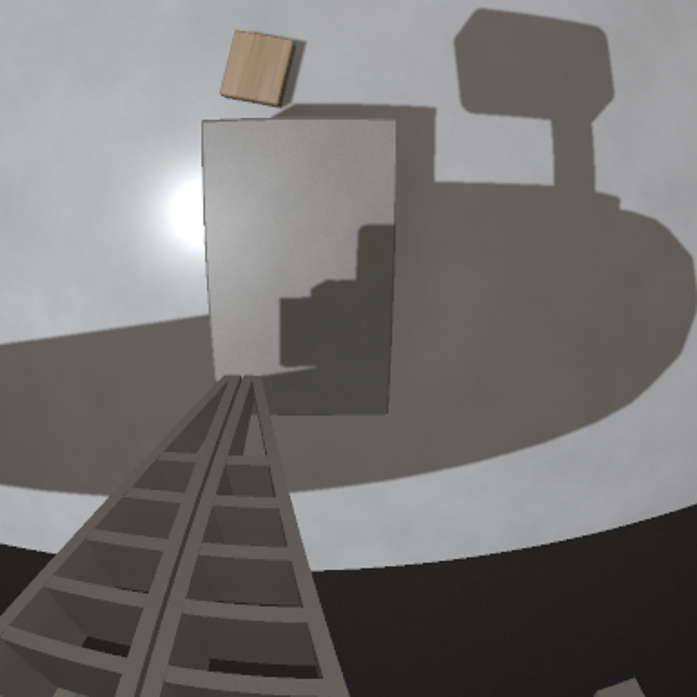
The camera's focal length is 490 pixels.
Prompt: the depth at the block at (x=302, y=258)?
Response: 14.1 cm

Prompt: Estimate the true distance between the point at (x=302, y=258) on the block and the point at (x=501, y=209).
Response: 11.9 cm

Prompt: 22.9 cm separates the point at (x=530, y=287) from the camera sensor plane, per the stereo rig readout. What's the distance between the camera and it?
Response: 22.9 cm

